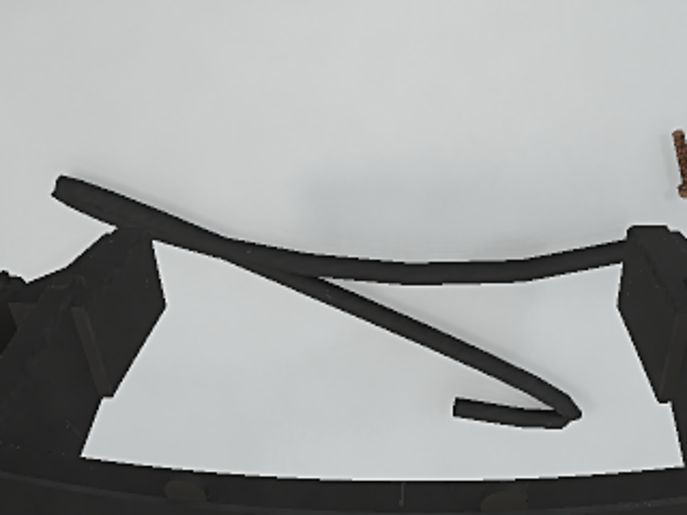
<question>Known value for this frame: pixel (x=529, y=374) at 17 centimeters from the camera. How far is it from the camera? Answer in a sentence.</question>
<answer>The camera is separated from pixel (x=529, y=374) by 17 centimeters.</answer>
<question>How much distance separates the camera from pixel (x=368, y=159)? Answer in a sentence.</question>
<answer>The camera depth at pixel (x=368, y=159) is 15.2 centimeters.</answer>
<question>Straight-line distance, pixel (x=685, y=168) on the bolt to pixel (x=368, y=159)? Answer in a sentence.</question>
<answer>The segment joining pixel (x=685, y=168) on the bolt and pixel (x=368, y=159) has a length of 7.4 centimeters.</answer>
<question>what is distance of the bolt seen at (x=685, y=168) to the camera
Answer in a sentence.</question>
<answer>The depth of the bolt seen at (x=685, y=168) is 13.7 centimeters.</answer>
